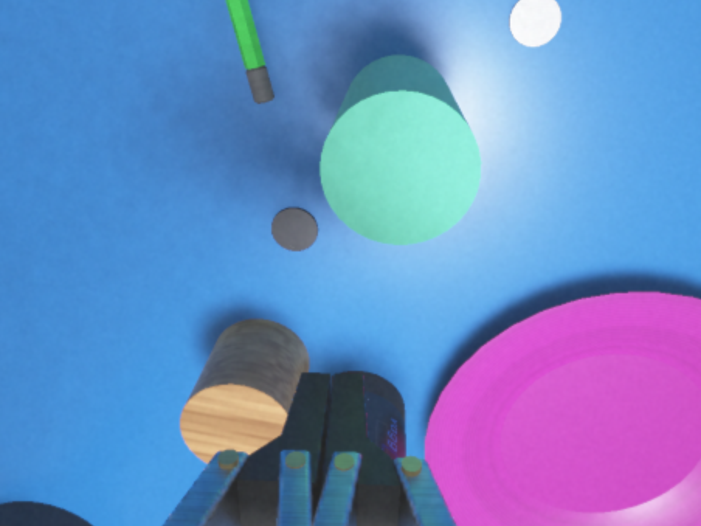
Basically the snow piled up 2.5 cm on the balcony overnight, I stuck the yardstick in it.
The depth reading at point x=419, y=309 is 26.9 cm.
